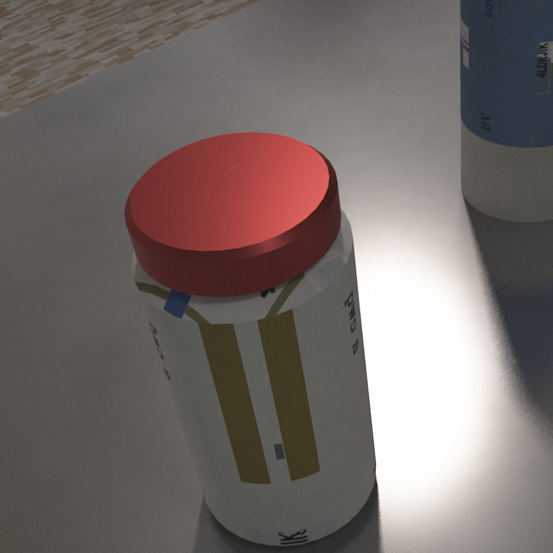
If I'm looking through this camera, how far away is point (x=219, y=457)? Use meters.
0.261 meters
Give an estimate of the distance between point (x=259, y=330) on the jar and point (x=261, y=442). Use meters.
0.044 meters
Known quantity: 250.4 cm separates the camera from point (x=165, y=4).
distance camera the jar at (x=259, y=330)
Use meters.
0.243 meters
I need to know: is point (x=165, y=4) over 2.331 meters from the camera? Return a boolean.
True
